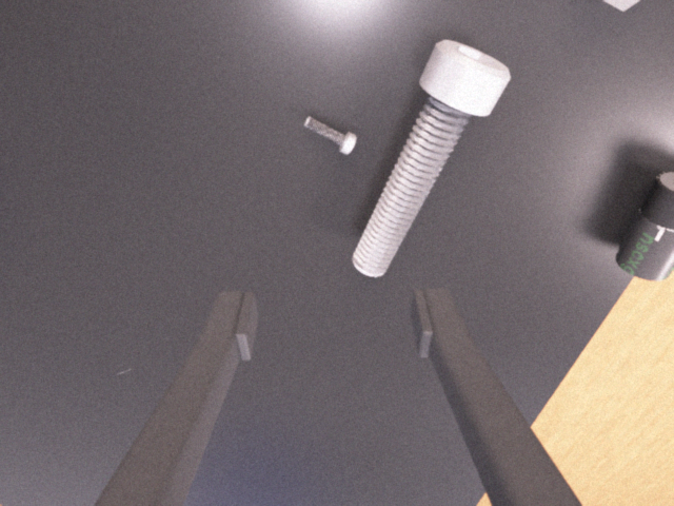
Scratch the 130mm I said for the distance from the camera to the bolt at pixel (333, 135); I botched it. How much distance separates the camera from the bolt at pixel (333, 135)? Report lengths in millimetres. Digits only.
189

